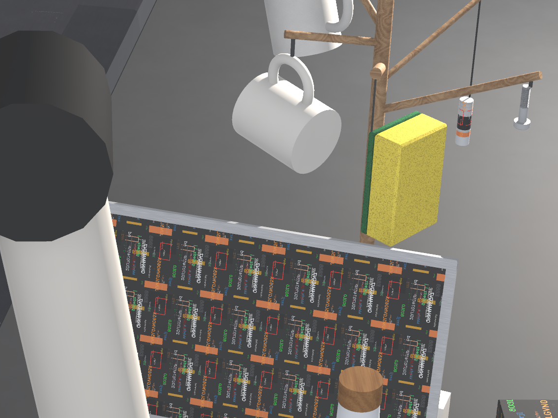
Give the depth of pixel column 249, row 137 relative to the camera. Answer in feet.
5.3

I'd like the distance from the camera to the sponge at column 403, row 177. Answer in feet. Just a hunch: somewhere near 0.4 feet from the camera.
4.9

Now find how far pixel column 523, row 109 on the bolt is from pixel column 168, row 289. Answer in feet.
1.2

